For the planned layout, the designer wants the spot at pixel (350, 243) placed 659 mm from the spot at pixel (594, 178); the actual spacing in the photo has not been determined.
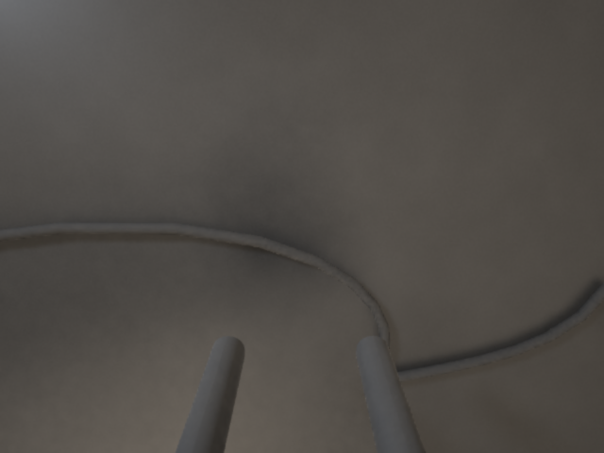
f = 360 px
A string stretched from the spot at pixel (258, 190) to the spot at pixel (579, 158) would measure 131 mm.
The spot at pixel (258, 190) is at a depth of 138 mm.
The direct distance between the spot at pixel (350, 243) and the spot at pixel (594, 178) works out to 104 mm.
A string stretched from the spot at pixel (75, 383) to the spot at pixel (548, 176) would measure 213 mm.
